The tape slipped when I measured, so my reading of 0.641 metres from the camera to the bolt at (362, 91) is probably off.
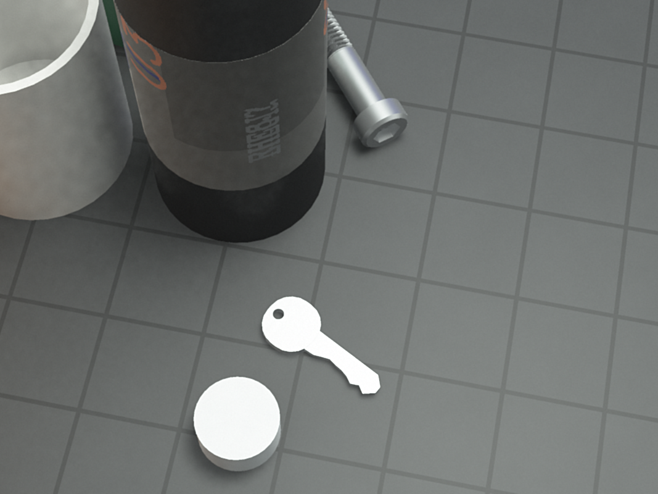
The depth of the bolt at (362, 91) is 0.47 metres.
